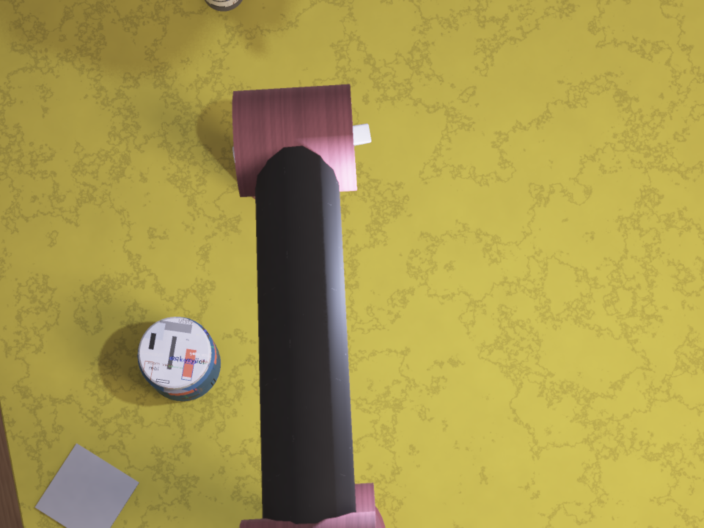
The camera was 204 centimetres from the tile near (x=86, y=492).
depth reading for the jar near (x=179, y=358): 197 centimetres.
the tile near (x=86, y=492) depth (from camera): 204 centimetres.
